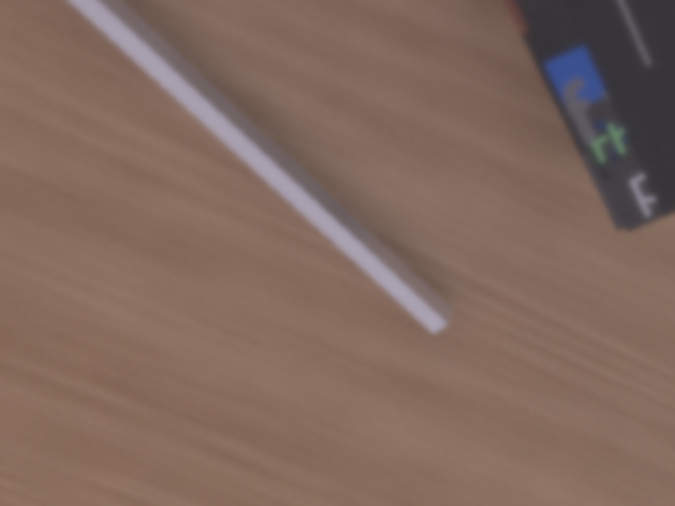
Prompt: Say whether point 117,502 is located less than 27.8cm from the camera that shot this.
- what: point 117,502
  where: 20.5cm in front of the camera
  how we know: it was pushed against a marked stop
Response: yes

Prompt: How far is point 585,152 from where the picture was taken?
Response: 14.6cm

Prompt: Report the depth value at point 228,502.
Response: 20.4cm

